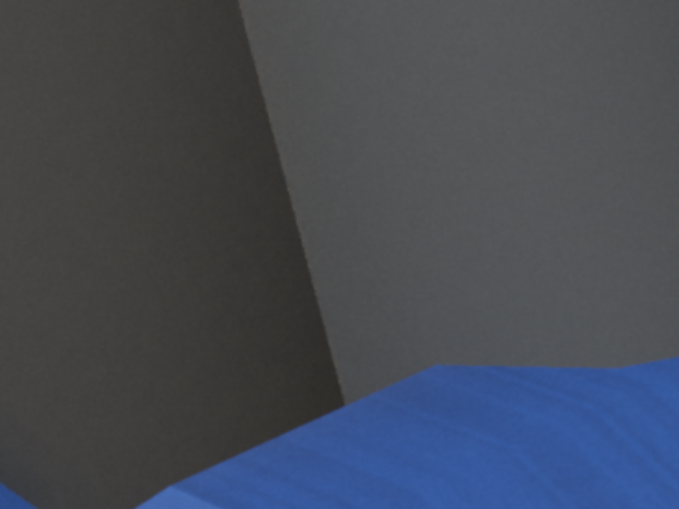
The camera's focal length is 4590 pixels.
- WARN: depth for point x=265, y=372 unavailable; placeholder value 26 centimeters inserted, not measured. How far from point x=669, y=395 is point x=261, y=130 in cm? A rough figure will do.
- Just about 22 centimeters.
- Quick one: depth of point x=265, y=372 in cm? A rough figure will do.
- The camera is 59 centimeters from point x=265, y=372.
